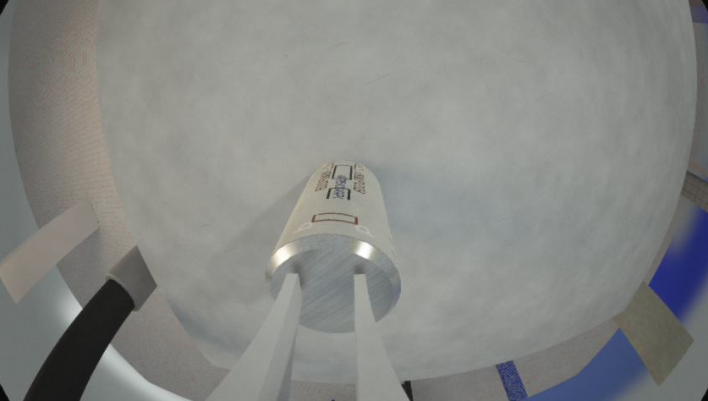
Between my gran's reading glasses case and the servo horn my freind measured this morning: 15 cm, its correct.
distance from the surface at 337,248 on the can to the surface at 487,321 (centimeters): 33
